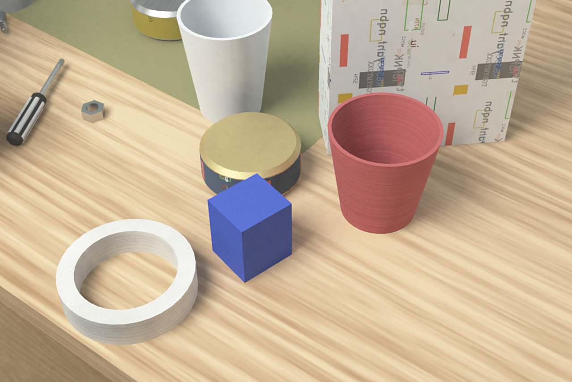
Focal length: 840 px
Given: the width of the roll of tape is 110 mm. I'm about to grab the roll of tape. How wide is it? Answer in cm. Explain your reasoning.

Real span = 11.0 cm (as stated)
No estimate is needed, so the answer is 11.0 cm.
